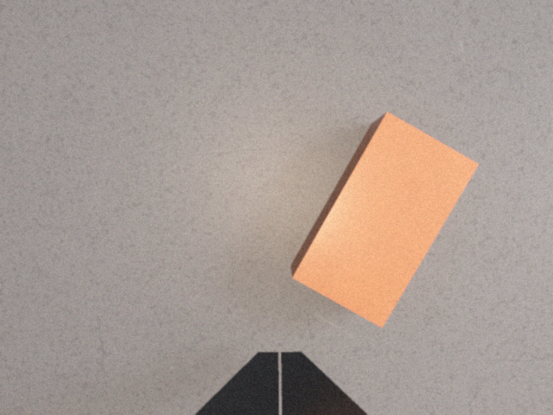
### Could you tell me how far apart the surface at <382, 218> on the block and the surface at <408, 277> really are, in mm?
17 mm

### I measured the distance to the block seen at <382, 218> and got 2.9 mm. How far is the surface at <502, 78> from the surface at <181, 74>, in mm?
96 mm

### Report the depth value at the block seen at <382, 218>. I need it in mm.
I think there's been a mix-up: it looks like 87 mm, not 2.9 mm.

